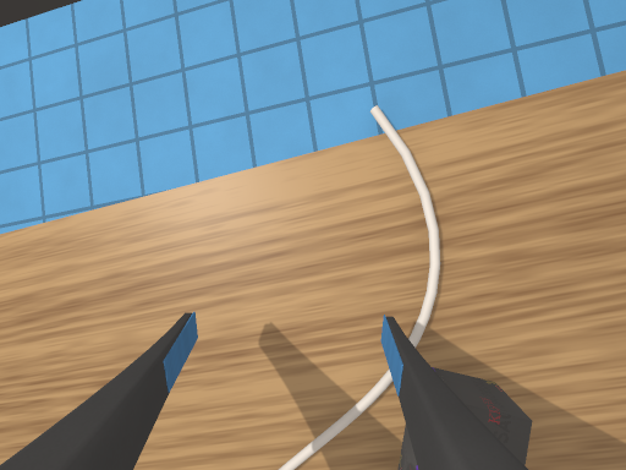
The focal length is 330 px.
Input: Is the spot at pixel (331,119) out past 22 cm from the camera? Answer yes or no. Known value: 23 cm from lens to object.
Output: yes
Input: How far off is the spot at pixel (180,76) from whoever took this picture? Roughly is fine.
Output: 25 cm
